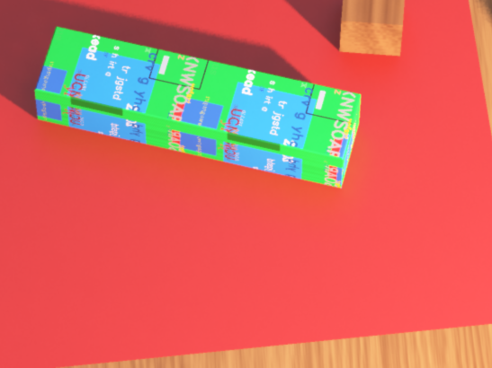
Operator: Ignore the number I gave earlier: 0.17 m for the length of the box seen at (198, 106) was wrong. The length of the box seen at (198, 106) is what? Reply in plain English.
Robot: The longest visible dimension of the box seen at (198, 106) is 0.19 m.
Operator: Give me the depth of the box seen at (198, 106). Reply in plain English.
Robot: The range from the camera to the box seen at (198, 106) is 1.87 m.
